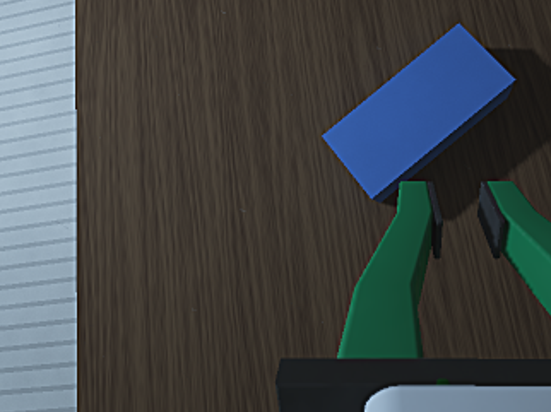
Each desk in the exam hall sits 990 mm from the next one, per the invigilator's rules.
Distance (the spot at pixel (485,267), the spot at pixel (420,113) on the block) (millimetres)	105
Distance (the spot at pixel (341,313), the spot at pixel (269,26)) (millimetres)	216
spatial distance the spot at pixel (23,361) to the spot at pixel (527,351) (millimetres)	348
